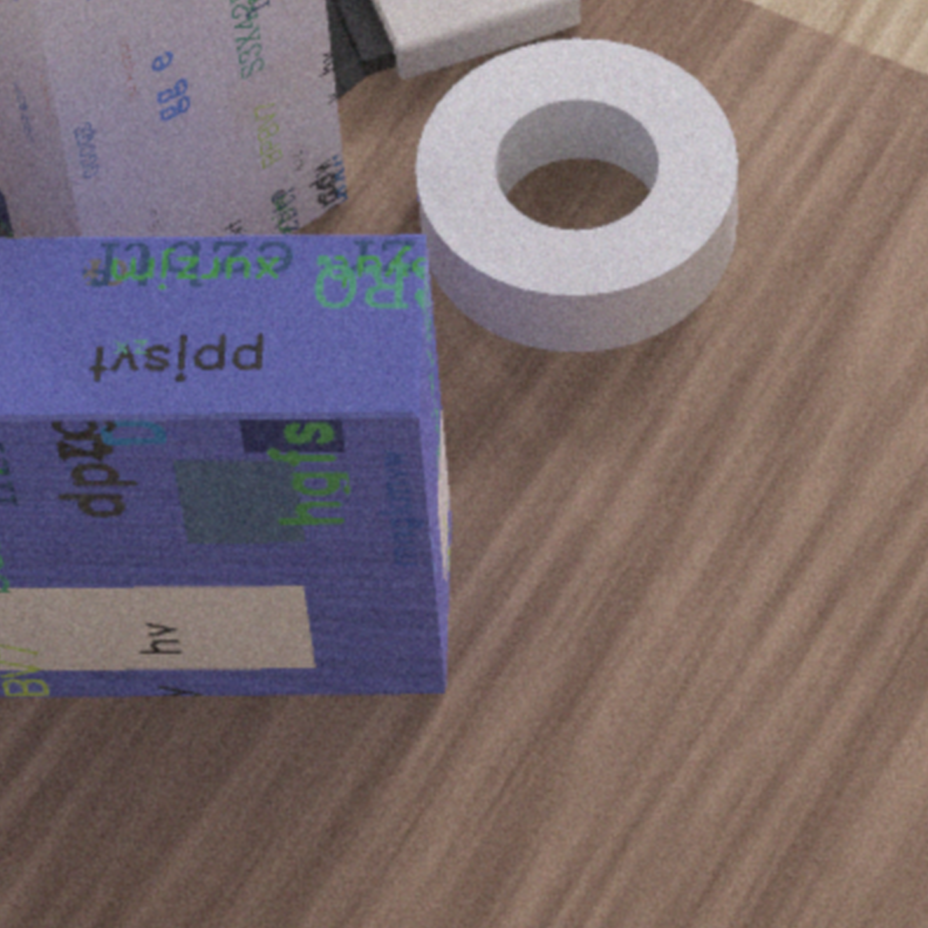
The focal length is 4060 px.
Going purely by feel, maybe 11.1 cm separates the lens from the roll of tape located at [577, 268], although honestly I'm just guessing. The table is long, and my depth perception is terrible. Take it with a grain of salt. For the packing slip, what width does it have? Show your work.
Depth ≈ 78.4 cm
Edges: (420, 195), (737, 195)
Apparent span = 737 - 420 = 317 px
Real span = depth * apparent span / focal length = 78.4 * 317 / 4060 = 6.1 cm
